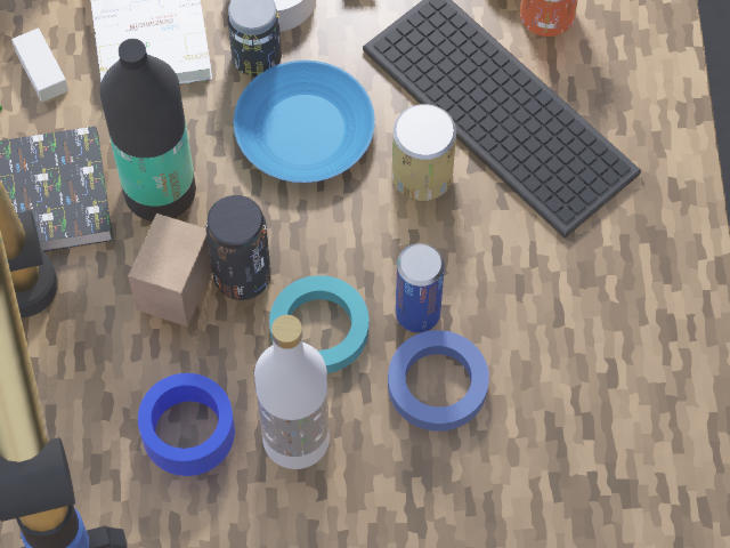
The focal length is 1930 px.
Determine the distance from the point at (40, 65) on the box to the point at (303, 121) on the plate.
I'd say 0.33 meters.
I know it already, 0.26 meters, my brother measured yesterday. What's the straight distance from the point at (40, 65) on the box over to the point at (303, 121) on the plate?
You said it's 0.26 meters.
